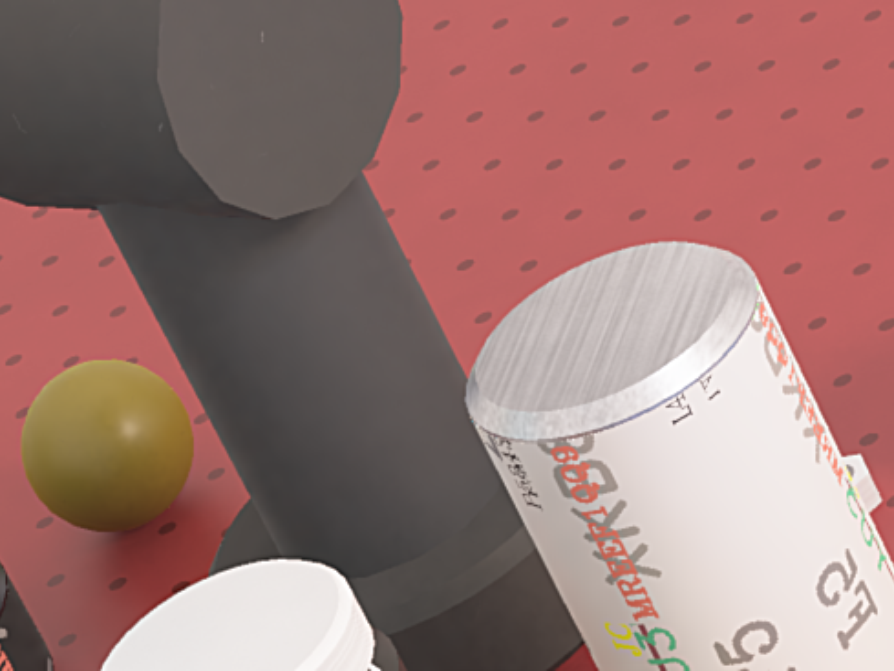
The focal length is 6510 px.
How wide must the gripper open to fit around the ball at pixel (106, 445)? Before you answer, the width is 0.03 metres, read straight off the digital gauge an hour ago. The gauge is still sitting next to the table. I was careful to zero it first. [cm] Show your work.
True size ≈ 3.0 cm, as given
There's nothing to calculate: the width is 3.0 cm.
